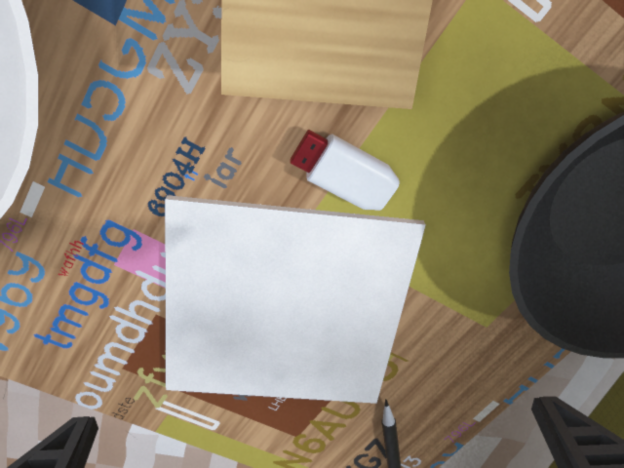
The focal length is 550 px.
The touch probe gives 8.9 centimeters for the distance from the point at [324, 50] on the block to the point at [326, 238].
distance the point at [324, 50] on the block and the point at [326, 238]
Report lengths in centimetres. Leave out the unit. 8.9
